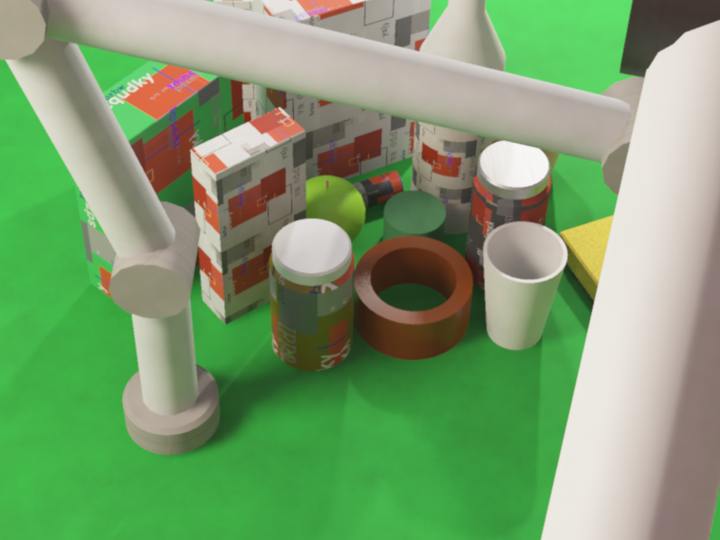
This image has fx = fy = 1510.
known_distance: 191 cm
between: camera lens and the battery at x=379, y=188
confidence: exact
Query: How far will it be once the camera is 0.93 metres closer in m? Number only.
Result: 0.98
